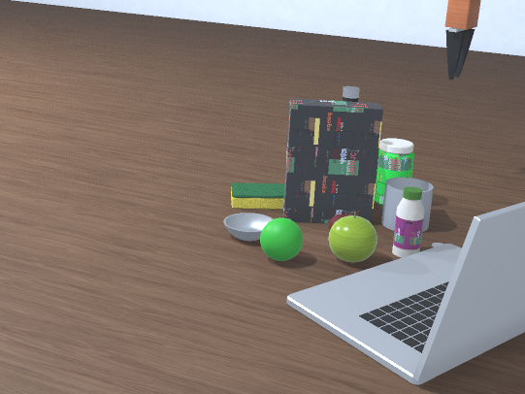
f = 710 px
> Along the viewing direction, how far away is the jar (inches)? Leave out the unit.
53.3
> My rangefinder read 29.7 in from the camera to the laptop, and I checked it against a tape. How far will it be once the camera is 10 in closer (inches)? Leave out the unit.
19.7
